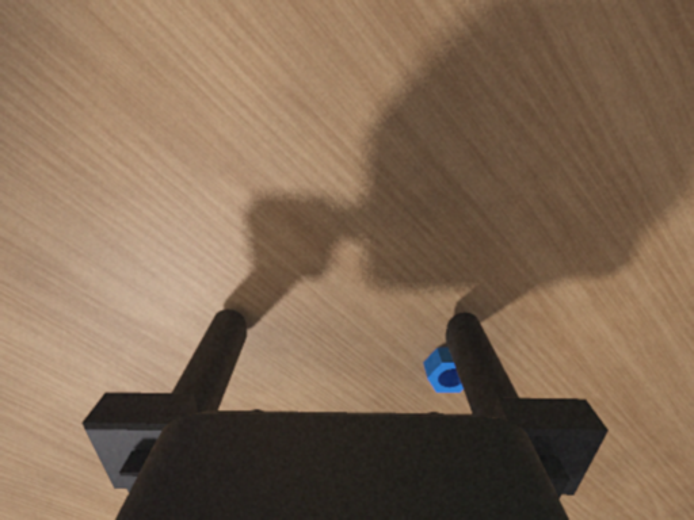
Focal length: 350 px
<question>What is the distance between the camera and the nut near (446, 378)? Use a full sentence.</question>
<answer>The nut near (446, 378) is at a depth of 14.2 cm.</answer>
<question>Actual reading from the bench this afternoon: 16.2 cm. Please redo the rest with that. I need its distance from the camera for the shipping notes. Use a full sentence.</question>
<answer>The nut near (446, 378) has a depth from the camera of 16.2 cm.</answer>
